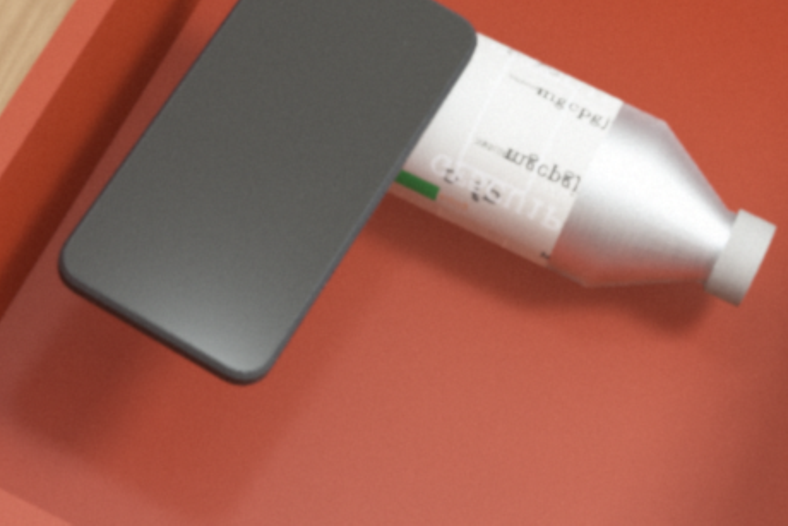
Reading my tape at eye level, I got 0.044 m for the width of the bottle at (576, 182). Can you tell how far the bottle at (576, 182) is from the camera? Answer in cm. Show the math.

True size = 4.4 cm, as given
Edges: (553, 269), (631, 107)
Size in the image = sqrt((631 - 553)**2 + (269 - 107)**2) = 180 px
Focal length ~ 3210 px
Depth = focal length * true size / size in the image = 3210 * 4.4 / 180 = 78.5 cm
